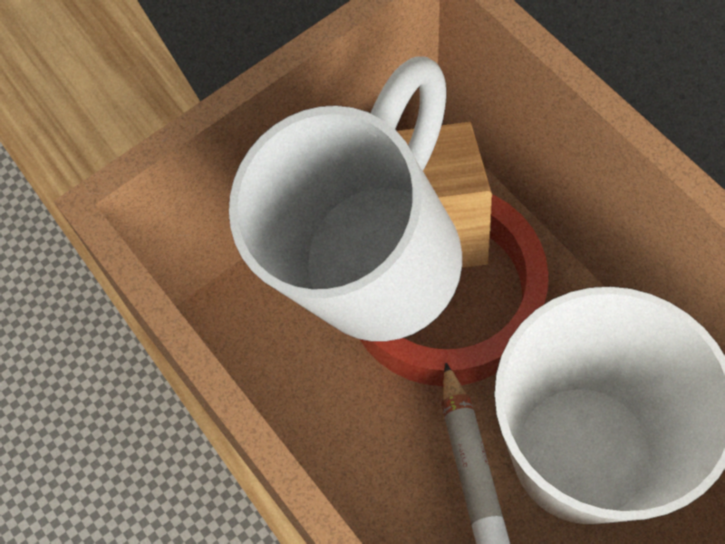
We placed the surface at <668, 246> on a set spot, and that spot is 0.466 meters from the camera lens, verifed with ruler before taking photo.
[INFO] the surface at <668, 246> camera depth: 0.466 meters
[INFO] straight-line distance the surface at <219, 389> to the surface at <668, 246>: 0.215 meters
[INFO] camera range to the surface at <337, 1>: 0.642 meters
